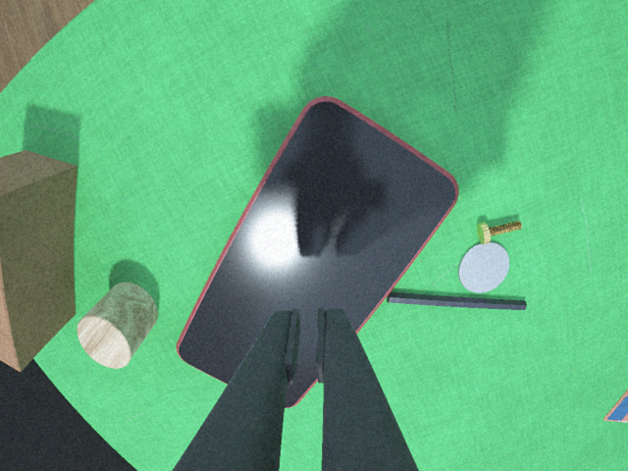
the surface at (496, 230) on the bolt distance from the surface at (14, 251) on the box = 20 cm
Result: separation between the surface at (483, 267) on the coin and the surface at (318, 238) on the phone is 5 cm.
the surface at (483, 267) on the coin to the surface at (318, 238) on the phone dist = 5 cm
